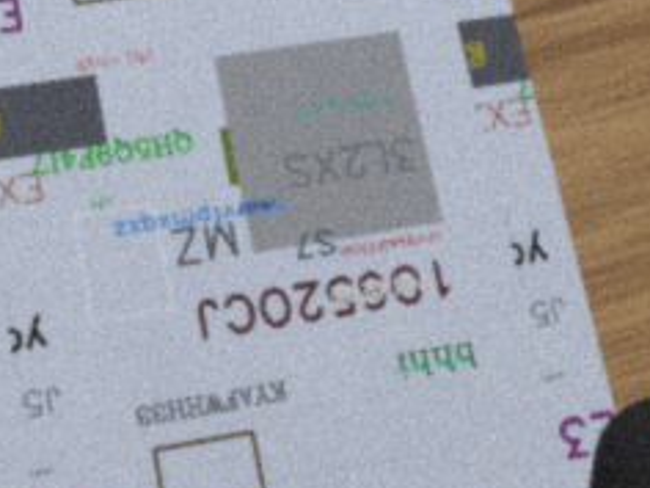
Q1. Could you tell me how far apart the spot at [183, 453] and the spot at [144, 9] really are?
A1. 0.08 m

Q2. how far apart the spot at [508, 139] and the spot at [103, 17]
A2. 0.079 m

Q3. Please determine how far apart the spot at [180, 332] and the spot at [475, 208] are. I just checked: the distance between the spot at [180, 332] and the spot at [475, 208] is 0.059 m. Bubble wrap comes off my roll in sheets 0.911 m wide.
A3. 0.059 m

